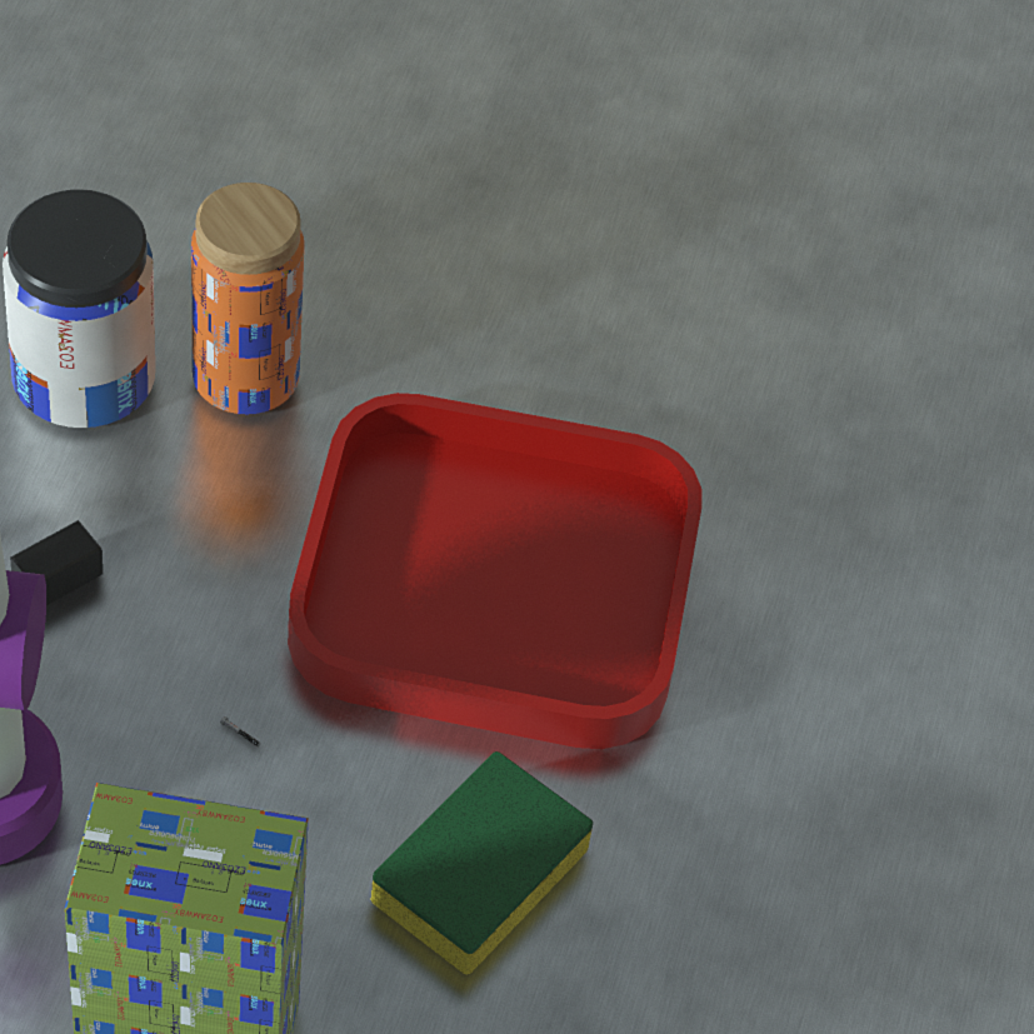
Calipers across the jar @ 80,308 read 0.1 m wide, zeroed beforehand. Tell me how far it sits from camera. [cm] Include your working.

True span ≈ 10.0 cm (as stated)
Opposite edges: (6, 310), (152, 306)
Span in pixels = √((152 - 6)² + (310 - 306)²) = 146 px
Focal length ≈ 3110 px
Depth = focal length · true span / span in pixels = 3110 · 10.0 / 146 = 213.0 cm
